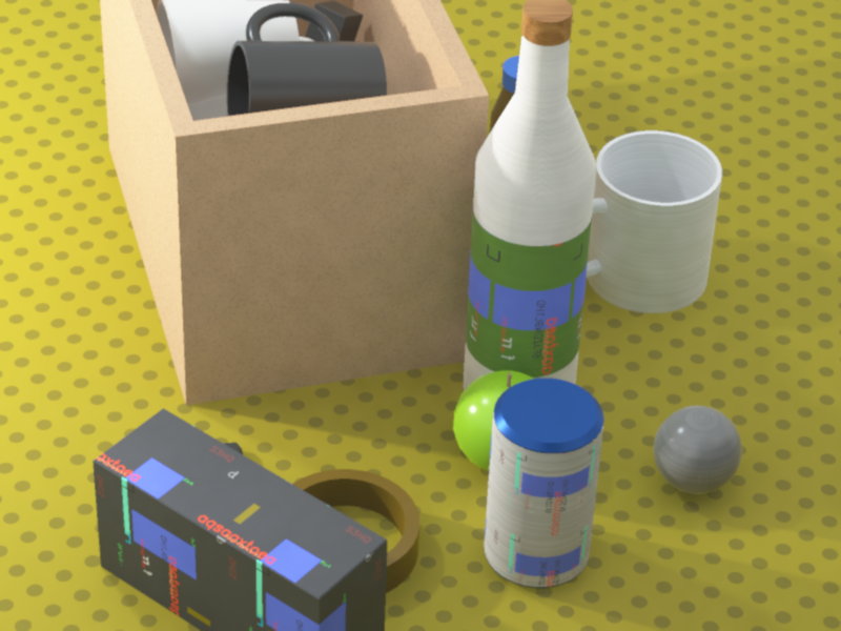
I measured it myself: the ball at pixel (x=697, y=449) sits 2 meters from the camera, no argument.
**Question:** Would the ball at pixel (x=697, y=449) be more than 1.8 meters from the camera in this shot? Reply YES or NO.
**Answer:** YES.

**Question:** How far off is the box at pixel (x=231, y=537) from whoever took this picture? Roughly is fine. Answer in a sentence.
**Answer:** The depth is 1.8 meters.

